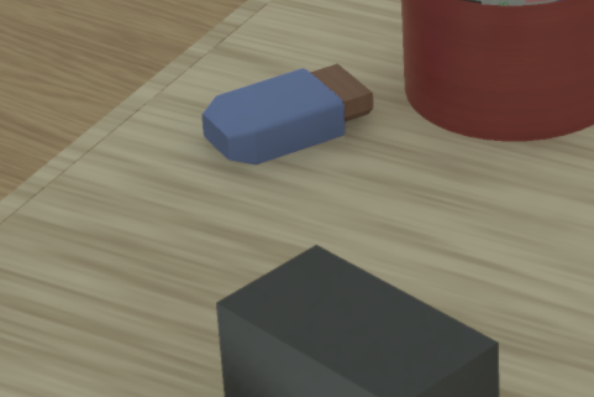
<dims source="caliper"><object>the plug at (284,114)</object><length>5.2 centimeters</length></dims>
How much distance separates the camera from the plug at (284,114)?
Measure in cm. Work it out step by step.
True size ≈ 5.2 cm (your figure)
Edge pixels: (208, 139), (366, 86)
Apparent size = √((366 − 208)² + (139 − 86)²) = 167 px
Focal length ≈ 2350 px
Depth = focal length × true size ÷ apparent size = 2350 × 5.2 ÷ 167 = 73.2 cm
